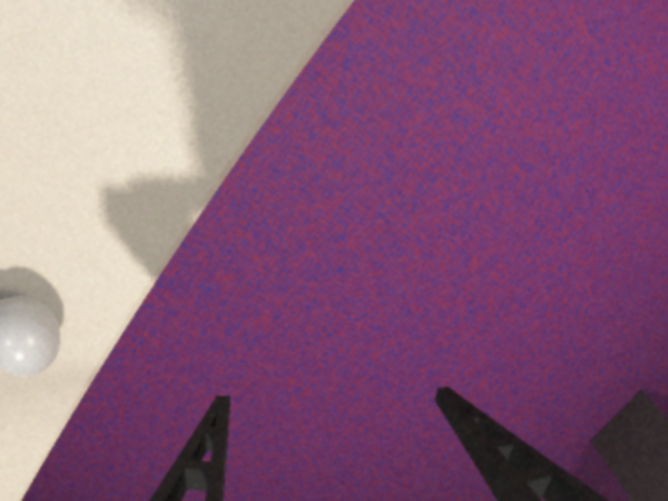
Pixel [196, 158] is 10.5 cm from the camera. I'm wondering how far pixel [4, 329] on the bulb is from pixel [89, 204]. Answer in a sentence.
The 3D distance between pixel [4, 329] on the bulb and pixel [89, 204] comes to 4.5 cm.
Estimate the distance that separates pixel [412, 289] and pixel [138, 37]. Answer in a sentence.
The 3D distance between pixel [412, 289] and pixel [138, 37] comes to 96.7 cm.
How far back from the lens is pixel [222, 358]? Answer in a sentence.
Pixel [222, 358] sits 99.9 cm from the camera.
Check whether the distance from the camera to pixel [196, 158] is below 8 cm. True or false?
false
